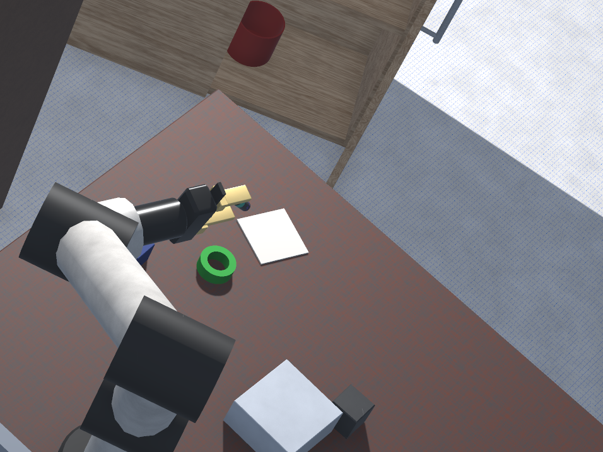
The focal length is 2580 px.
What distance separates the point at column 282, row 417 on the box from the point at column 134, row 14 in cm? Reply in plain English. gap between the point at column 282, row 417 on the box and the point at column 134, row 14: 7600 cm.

About 125 cm, going by the photo. Is 7600 cm a typo?

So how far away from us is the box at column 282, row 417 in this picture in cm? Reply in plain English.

It's about 341 cm away.

